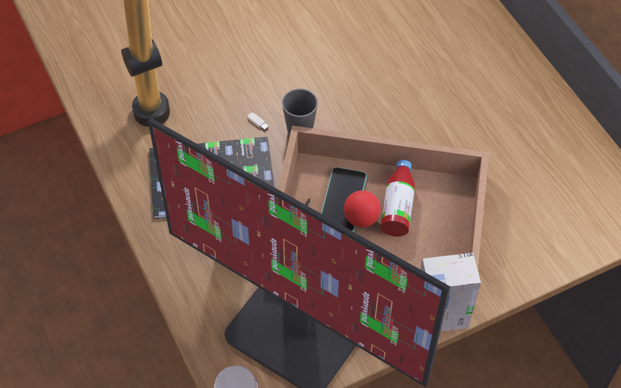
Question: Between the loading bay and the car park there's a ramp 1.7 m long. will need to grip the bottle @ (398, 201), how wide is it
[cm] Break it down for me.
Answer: Depth ≈ 215.4 cm
Opposite edges: (385, 196), (413, 200)
Span in pixels = √((413 − 385)² + (200 − 196)²) = 28 px
Focal length ≈ 1090 px
Actual span = depth × span in pixels / focal length = 215.4 × 28 / 1090 = 5.5 cm
